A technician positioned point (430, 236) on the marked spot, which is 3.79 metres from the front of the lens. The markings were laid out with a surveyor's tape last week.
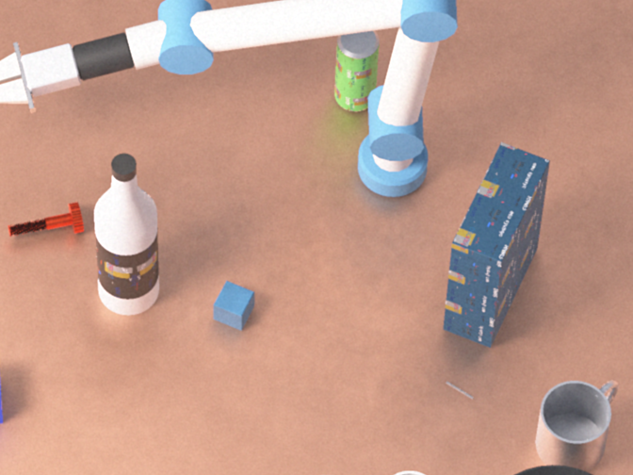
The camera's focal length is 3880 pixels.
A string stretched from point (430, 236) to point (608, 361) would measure 0.22 metres.
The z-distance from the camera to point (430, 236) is 3.79 metres.
